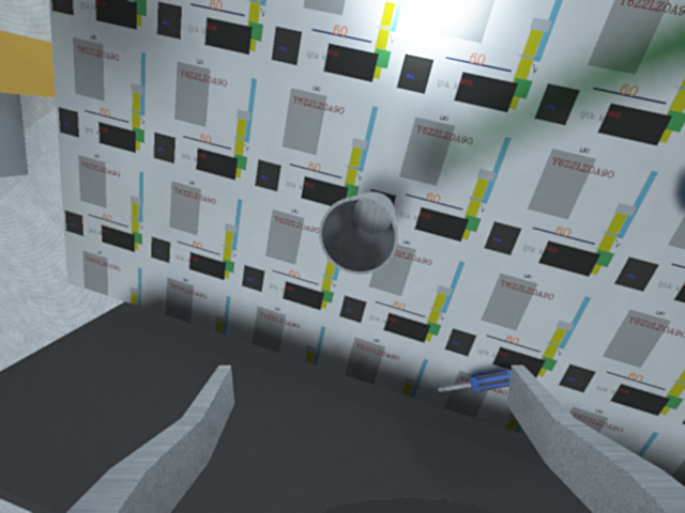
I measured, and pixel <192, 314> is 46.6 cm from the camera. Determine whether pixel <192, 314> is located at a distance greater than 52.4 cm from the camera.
nope
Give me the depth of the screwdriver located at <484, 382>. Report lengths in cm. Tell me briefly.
Depth: 39.2 cm.
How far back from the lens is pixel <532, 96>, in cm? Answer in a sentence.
The depth is 31.1 cm.
